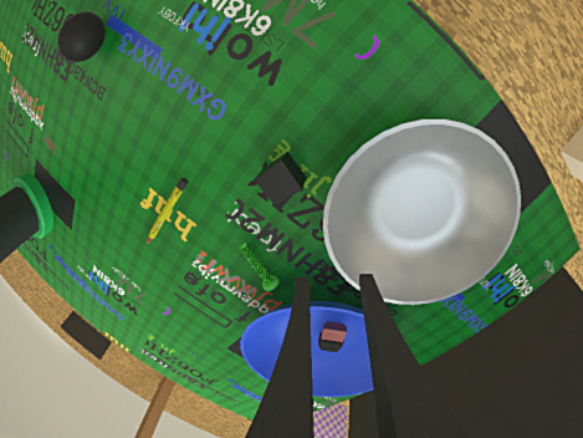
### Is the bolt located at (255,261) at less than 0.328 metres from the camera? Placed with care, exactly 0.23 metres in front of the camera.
yes

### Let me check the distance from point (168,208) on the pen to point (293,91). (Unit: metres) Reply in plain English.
The distance from point (168,208) on the pen to point (293,91) is 0.14 metres.

